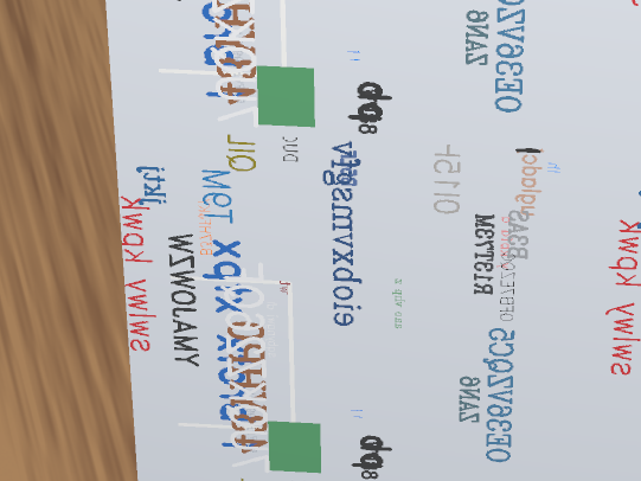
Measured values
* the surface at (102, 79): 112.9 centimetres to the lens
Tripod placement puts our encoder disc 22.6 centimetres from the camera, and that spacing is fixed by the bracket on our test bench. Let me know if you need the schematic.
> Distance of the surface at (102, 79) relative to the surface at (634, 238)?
about 40.8 centimetres
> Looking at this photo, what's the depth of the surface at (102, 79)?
112.9 centimetres
